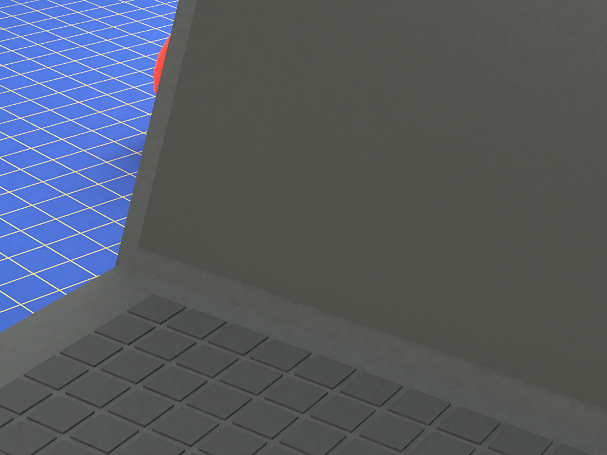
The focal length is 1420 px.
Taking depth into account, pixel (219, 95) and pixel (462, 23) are 10.4 cm apart.
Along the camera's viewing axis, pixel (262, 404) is 48.5 cm out.
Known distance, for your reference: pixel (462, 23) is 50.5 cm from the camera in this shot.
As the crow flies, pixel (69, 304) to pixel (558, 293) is 18.6 cm.
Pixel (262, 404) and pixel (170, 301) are 7.9 cm apart.
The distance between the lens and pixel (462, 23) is 50.5 cm.
